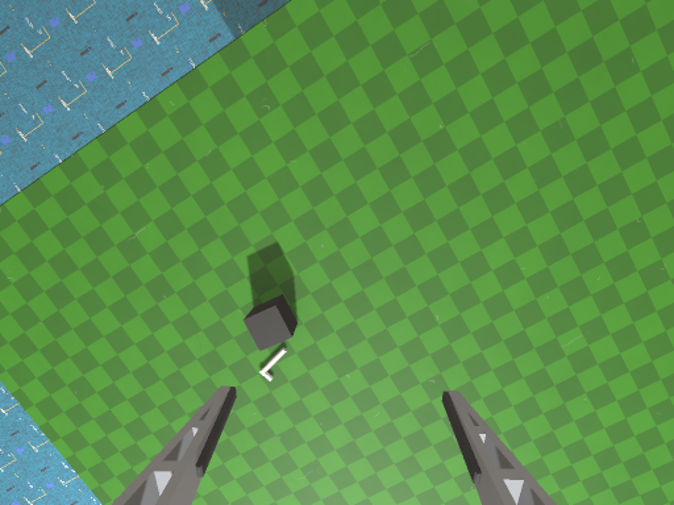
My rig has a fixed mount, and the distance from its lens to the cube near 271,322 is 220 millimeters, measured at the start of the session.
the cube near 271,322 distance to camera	220 millimeters
